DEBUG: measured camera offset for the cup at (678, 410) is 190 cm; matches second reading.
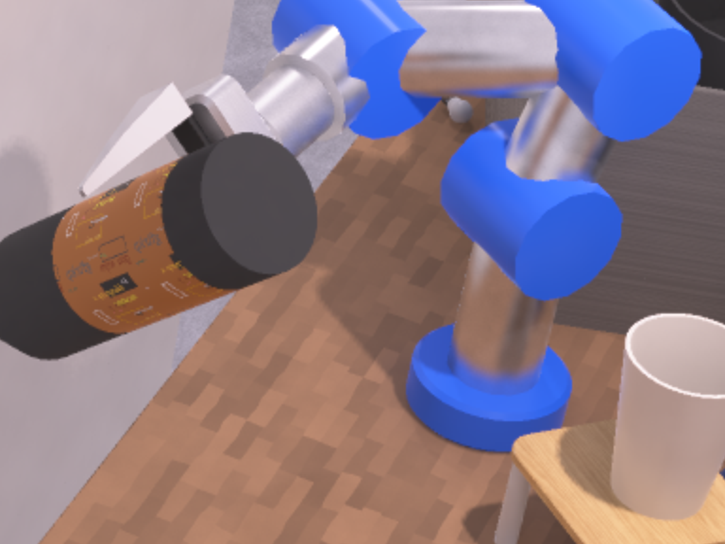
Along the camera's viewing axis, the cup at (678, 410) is 190 cm out.
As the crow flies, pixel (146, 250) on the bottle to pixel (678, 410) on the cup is 34 cm.
